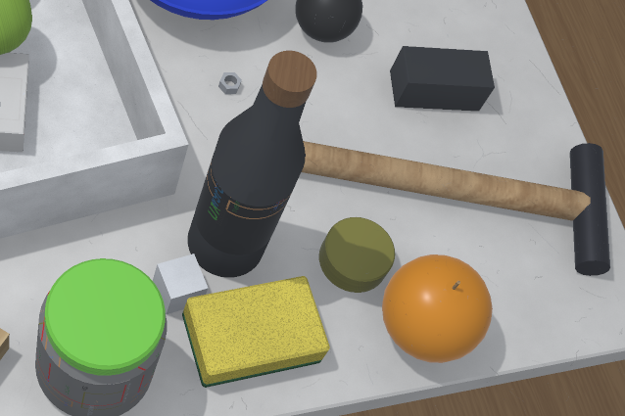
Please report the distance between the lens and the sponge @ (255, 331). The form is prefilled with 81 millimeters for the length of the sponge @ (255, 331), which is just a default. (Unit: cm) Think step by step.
Actual size: about 9.7 cm
Endpoints: (190, 344), (319, 316)
Apparent size = sqrt((319 - 190)^2 + (344 - 316)^2) = 132 px
Focal length: about 1170 px
Distance = focal length * actual size / apparent size = 1170 * 9.7 / 132 = 86.0 cm
